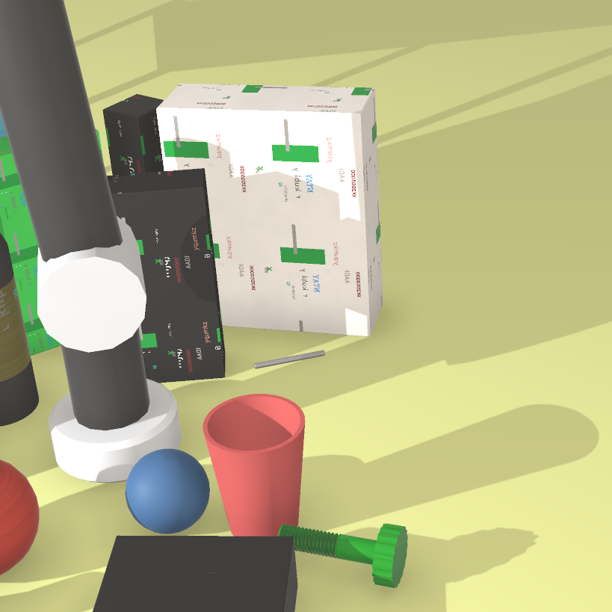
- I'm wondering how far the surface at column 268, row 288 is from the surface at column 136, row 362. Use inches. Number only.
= 7.7
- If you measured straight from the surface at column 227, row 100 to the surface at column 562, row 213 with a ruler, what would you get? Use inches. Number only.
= 15.8
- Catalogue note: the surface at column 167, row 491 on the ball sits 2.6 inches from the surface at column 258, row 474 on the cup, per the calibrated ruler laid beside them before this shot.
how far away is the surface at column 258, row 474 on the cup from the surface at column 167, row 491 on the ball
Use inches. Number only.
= 2.6
